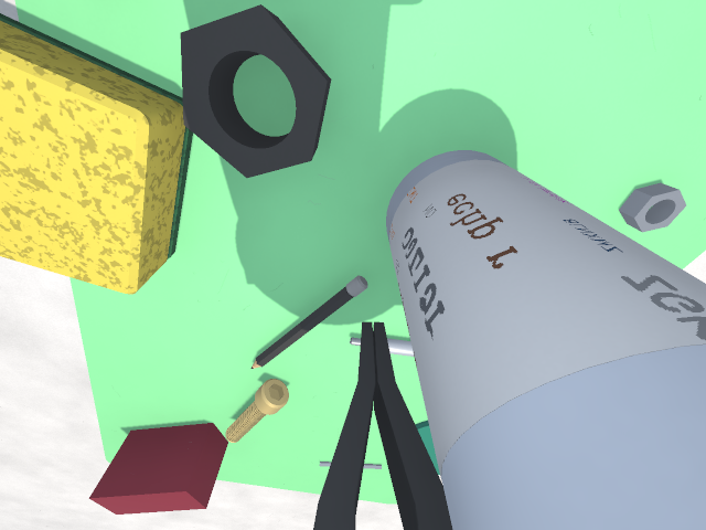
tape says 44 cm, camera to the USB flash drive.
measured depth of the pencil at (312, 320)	15 cm
